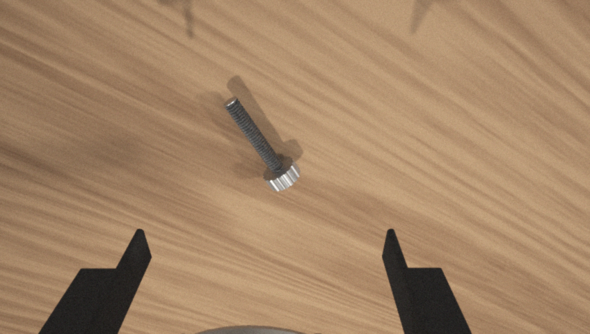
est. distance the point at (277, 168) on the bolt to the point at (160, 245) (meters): 0.132
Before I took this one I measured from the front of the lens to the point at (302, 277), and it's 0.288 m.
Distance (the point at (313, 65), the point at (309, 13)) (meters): 0.026
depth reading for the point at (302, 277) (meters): 0.288
